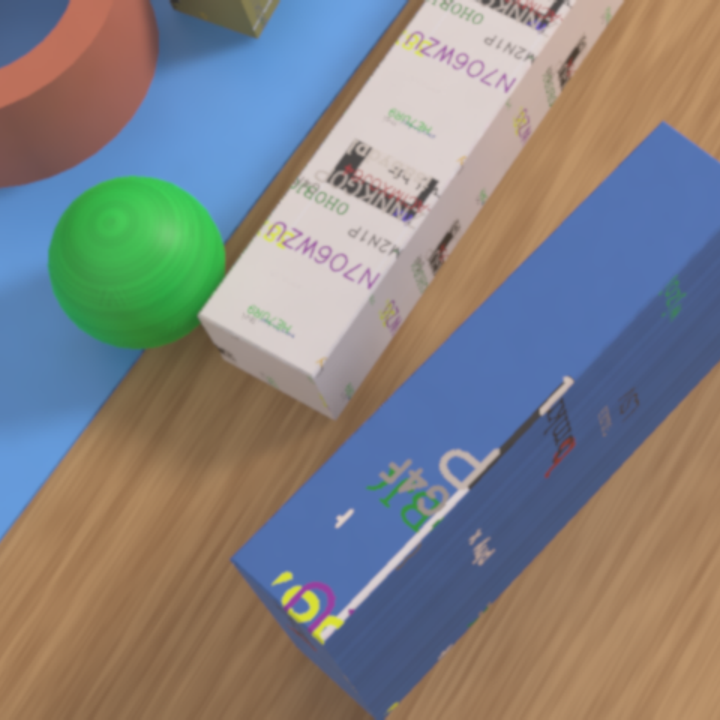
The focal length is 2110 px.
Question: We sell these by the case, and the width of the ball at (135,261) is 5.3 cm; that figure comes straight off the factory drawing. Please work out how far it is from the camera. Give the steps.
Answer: Actual size ≈ 5.3 cm (from the question)
Endpoints: (58, 220), (208, 300)
Size in pixels = √((208 − 58)² + (300 − 220)²) = 170 px
Distance from the camera = focal length × actual size ÷ size in pixels = 2110 × 5.3 ÷ 170 = 65.8 cm
